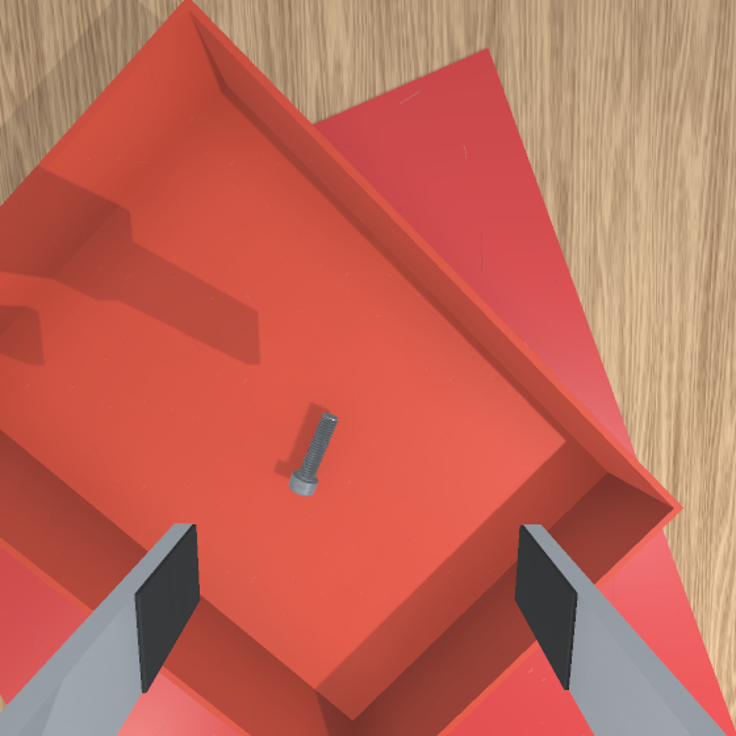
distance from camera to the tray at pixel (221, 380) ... 21 cm
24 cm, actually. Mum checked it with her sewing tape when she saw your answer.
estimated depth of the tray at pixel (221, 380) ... 24 cm
